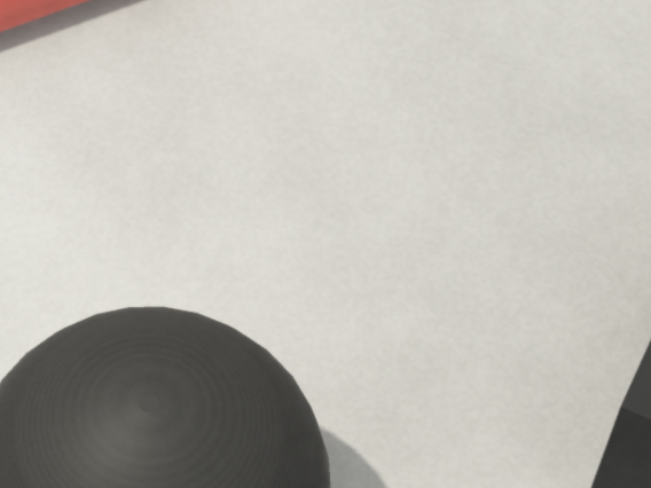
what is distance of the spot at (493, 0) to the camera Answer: 321 mm
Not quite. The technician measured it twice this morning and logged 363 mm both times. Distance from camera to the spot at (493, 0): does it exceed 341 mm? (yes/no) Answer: Yes
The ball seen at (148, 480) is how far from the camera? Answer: 269 mm
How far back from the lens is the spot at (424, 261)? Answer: 338 mm
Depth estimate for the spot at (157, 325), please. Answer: 282 mm
